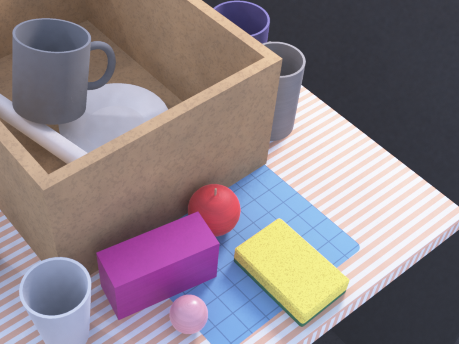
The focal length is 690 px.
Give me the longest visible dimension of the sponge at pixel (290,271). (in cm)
11.1
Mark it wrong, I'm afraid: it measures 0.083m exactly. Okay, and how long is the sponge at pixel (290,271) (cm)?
8.3
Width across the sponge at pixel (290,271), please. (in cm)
5.5
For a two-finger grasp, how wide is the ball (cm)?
2.9
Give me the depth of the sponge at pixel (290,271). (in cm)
55.2
